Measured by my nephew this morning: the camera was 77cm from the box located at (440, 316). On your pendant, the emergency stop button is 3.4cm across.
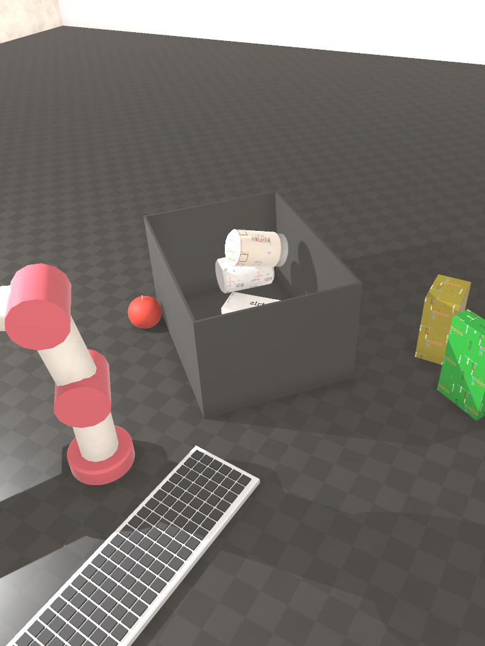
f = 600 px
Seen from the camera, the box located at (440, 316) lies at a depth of 77cm.
